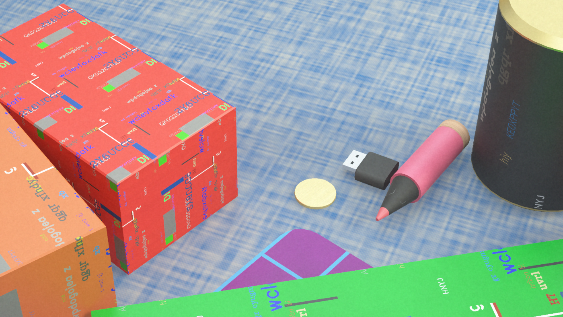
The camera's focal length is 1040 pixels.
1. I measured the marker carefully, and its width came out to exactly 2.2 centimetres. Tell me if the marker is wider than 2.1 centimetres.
yes
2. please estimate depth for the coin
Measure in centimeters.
66 centimetres
